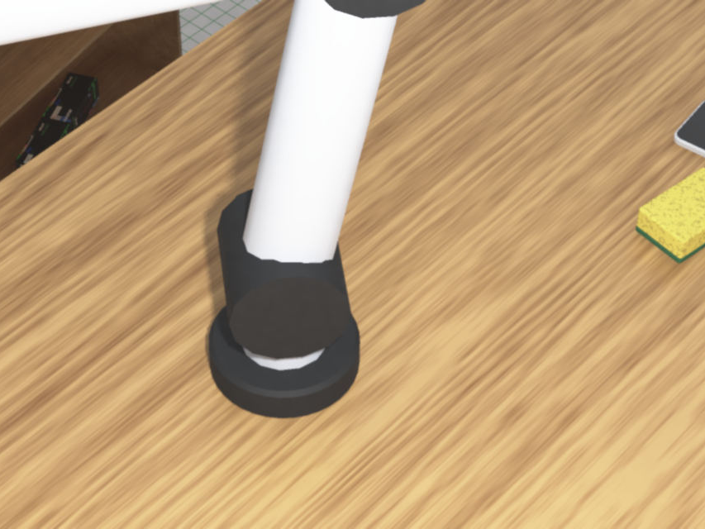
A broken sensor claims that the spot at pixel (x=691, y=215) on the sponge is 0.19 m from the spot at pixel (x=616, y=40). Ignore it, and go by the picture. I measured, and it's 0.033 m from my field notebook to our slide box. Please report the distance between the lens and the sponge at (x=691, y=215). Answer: about 1.77 m
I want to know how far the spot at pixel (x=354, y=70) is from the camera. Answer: about 1.4 m
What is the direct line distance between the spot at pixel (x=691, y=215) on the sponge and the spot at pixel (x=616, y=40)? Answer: about 0.28 m
